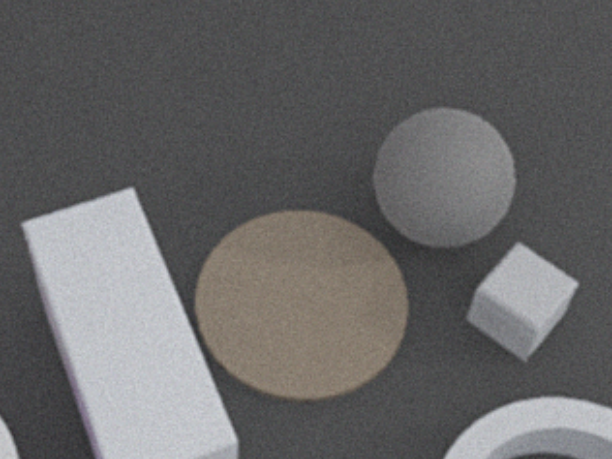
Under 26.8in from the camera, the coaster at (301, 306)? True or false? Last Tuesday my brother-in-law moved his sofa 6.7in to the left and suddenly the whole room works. true
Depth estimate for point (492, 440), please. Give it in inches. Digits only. 17.5
